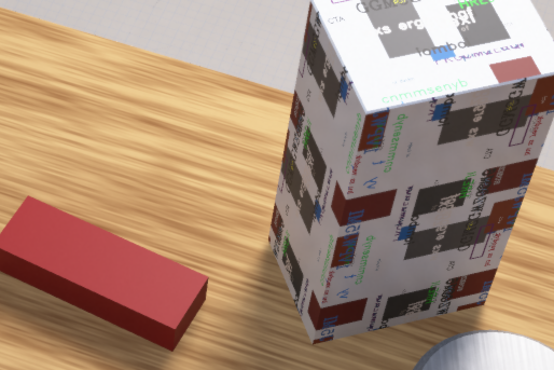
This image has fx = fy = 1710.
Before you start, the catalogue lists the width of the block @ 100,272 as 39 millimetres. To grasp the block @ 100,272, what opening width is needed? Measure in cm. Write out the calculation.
Real span ≈ 3.9 cm, as given
No estimate is needed, so the answer is 3.9 cm.
